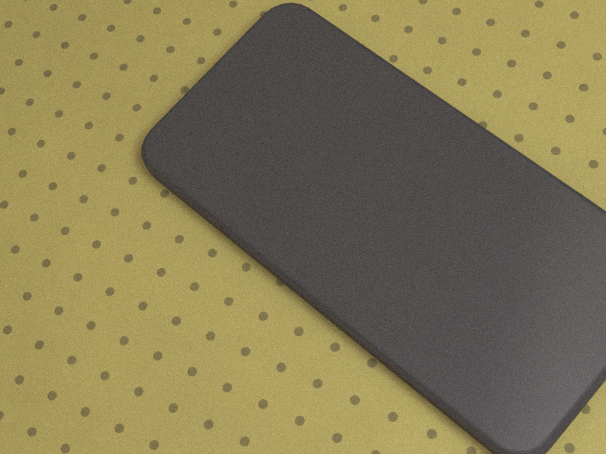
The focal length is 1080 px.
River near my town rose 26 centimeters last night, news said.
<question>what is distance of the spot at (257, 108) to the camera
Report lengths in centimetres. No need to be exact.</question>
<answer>32 centimeters</answer>
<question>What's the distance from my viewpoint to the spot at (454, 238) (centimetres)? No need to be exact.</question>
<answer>29 centimeters</answer>
